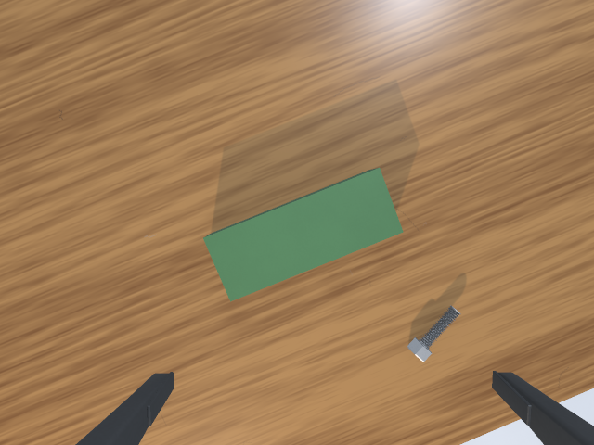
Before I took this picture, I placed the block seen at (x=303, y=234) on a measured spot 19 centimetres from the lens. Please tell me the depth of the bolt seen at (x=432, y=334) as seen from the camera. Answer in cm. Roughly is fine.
21 centimetres
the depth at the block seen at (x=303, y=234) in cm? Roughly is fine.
19 centimetres
